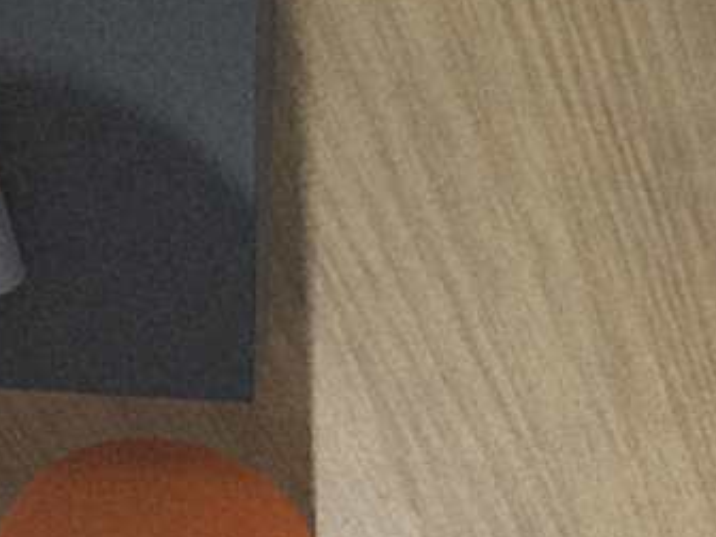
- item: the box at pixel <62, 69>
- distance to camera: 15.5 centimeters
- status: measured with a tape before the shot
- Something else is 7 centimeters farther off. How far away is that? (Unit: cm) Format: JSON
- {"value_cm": 22.5}
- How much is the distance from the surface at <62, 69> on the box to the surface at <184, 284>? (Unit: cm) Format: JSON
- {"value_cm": 4.5}
